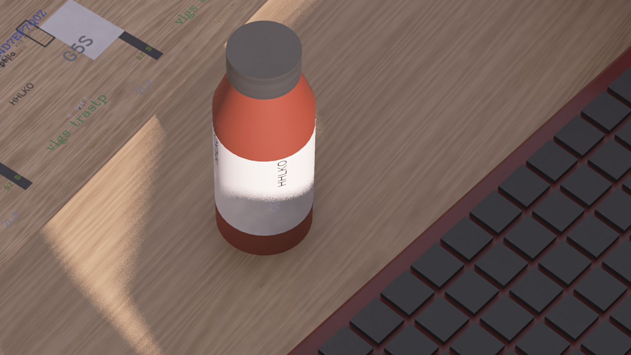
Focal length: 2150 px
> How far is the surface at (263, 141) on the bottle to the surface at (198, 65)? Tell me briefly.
Somewhere around 1140 millimeters.
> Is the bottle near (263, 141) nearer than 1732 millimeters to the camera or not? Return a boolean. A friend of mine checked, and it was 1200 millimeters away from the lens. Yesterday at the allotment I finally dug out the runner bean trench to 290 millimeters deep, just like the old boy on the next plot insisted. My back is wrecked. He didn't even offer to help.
True.
